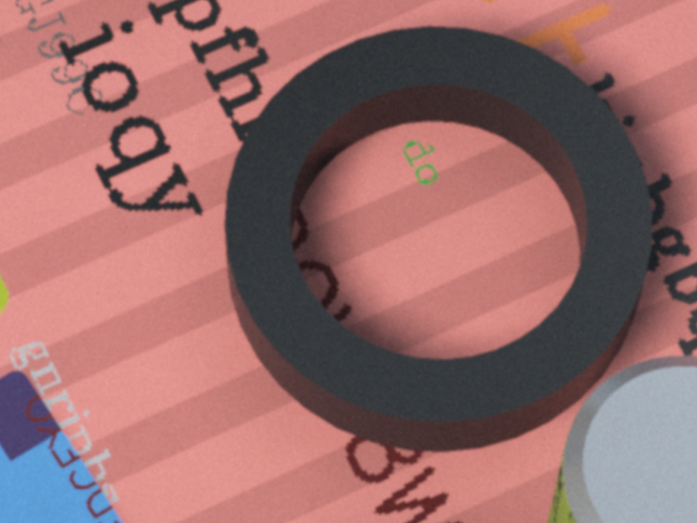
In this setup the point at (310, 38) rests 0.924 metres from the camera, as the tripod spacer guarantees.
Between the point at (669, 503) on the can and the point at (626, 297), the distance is 0.142 metres.
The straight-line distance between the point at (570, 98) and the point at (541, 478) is 0.099 metres.
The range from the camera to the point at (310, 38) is 0.924 metres.
